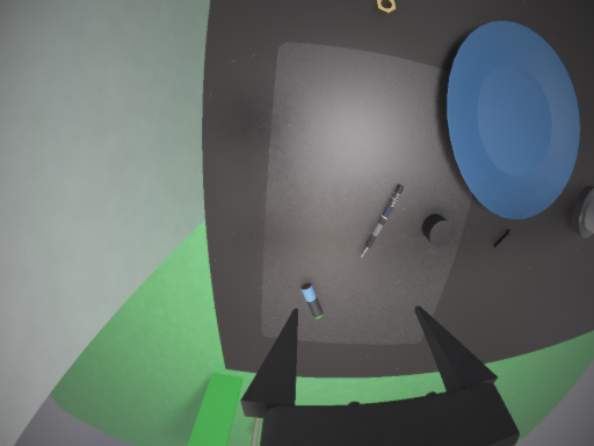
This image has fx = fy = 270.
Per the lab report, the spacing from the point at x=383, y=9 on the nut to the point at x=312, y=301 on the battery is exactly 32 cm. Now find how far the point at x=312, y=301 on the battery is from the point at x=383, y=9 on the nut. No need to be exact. 32 cm
